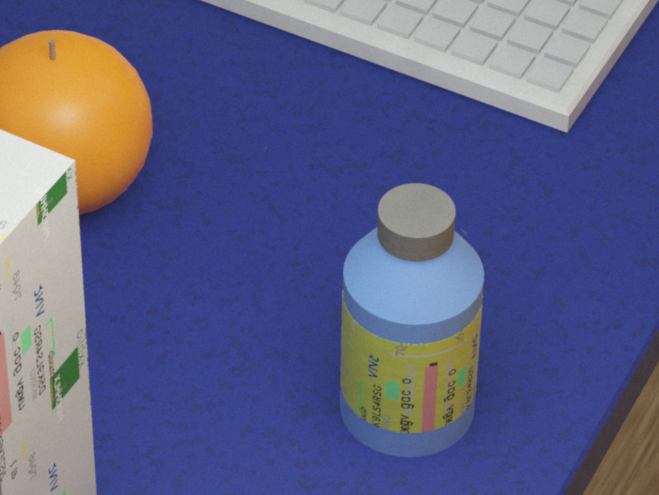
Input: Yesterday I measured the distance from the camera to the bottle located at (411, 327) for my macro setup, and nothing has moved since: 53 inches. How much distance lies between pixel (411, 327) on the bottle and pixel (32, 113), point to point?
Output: 9.1 inches
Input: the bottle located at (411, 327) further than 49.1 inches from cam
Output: yes
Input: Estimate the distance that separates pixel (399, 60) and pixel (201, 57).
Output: 4.1 inches
